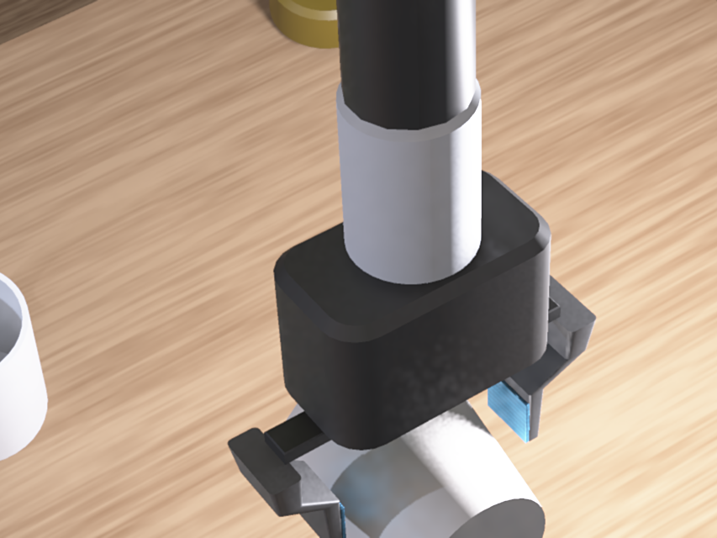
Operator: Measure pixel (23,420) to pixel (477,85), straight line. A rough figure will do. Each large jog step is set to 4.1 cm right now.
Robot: 52 cm
